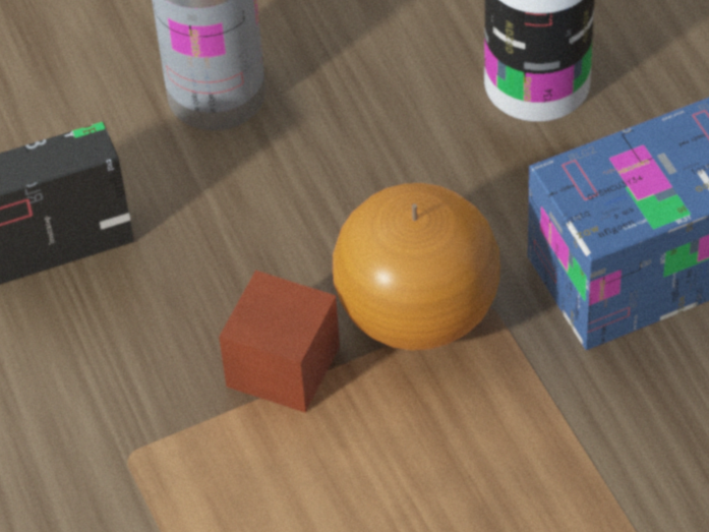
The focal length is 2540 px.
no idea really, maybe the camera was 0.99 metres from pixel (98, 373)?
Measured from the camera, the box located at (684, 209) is 1.21 metres away.
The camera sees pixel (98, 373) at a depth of 1.26 metres.
